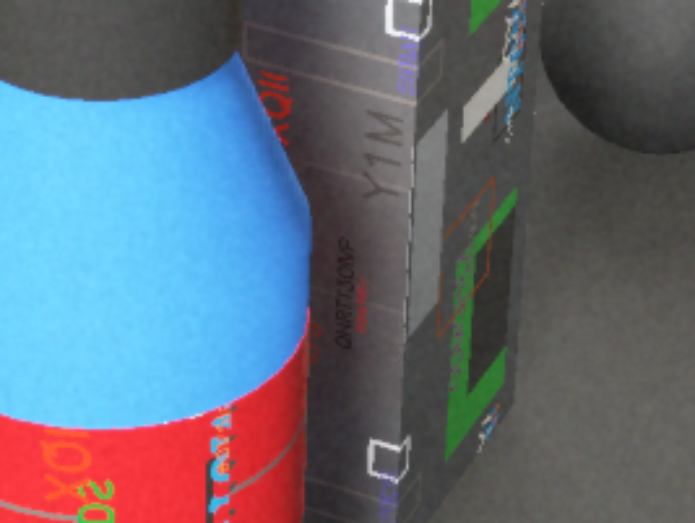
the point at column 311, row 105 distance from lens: 41.8 cm
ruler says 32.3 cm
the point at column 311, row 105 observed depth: 32.3 cm
